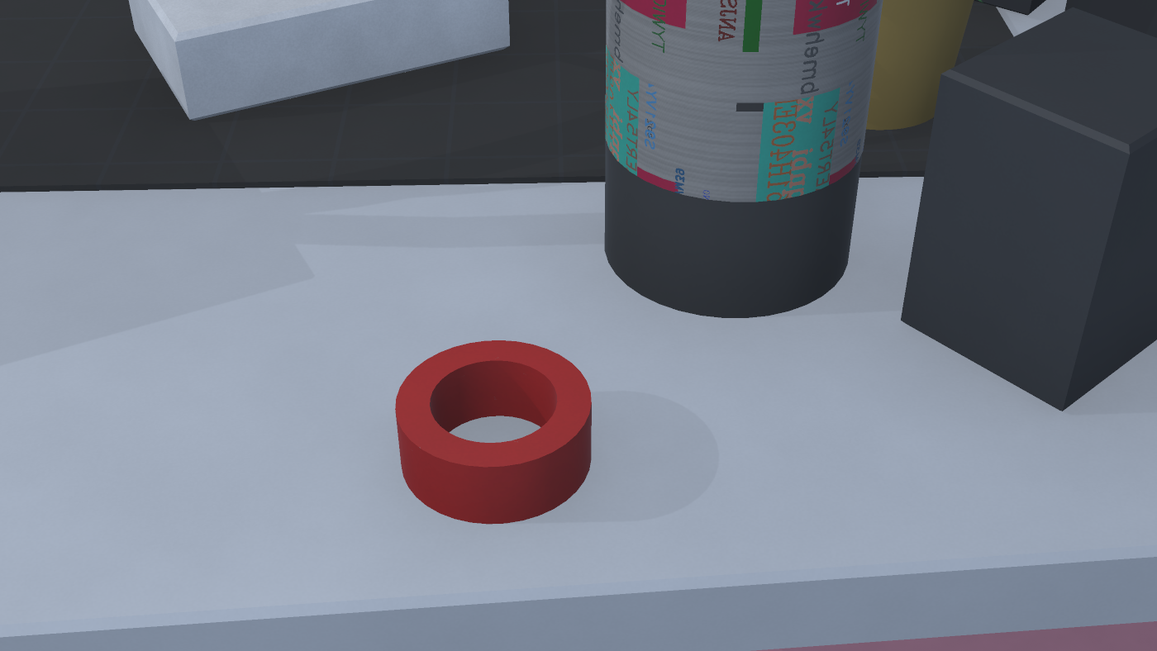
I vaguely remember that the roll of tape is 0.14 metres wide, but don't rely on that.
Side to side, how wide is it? 0.047 metres
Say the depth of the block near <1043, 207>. 0.362 metres
